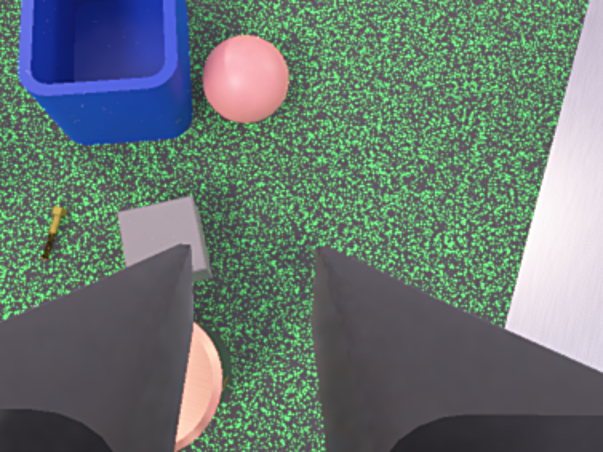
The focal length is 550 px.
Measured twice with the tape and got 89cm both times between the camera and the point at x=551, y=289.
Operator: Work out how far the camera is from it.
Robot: 89cm
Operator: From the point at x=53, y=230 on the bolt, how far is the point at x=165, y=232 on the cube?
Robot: 8cm
